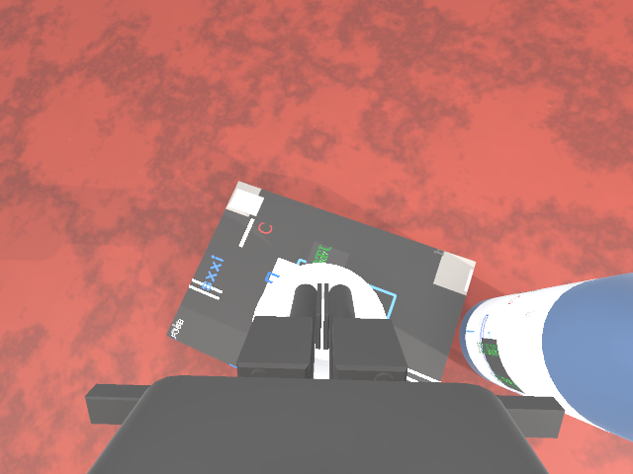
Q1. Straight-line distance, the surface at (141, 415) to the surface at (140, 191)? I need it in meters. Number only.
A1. 0.279

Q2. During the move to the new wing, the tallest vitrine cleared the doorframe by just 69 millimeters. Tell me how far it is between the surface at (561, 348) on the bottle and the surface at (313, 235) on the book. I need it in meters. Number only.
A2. 0.172

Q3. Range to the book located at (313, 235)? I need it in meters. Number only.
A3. 0.263

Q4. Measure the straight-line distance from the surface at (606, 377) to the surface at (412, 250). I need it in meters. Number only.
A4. 0.148

